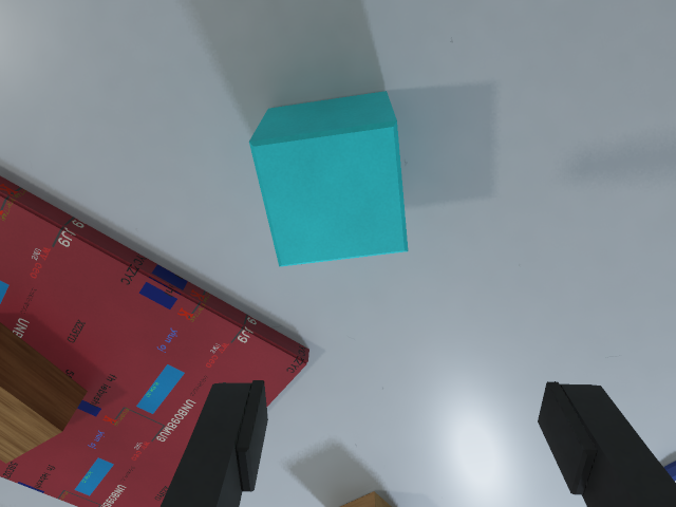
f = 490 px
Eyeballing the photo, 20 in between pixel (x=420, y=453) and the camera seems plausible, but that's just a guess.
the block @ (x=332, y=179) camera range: 5.5 in.
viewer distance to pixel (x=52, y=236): 7.3 in.
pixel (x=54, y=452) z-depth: 9.8 in.
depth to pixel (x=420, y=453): 10.2 in.
